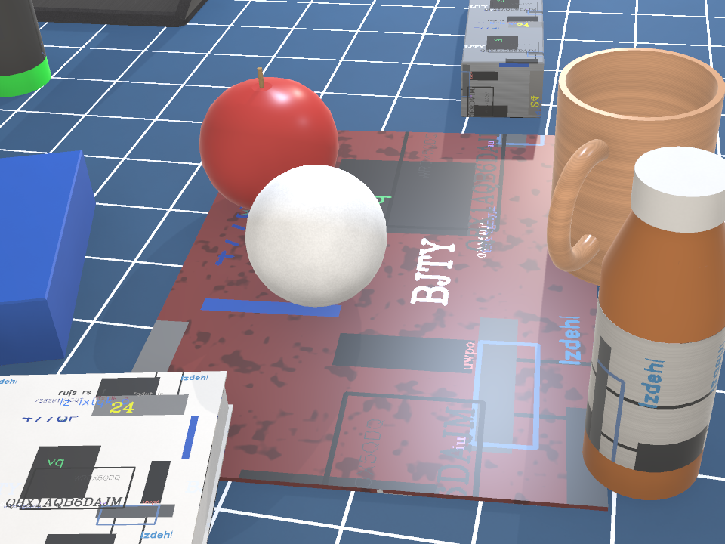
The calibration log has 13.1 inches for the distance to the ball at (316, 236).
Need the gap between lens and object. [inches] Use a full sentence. Seen from the camera, the ball at (316, 236) lies at a depth of 13.1 inches.
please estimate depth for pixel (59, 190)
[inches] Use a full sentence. The depth at pixel (59, 190) is 15.4 inches.
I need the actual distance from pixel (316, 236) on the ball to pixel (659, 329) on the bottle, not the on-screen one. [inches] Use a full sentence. A straight line from pixel (316, 236) on the ball to pixel (659, 329) on the bottle would be 4.9 inches long.
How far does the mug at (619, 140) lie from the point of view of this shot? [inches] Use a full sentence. The depth of the mug at (619, 140) is 13 inches.
